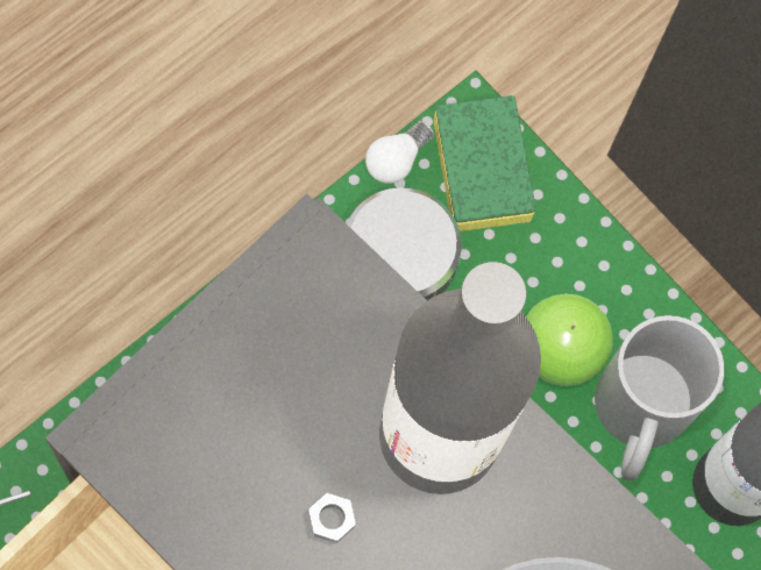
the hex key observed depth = 1.31 meters.
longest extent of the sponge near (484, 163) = 0.1 meters.
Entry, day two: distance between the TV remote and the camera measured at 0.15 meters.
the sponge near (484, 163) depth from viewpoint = 1.35 meters.
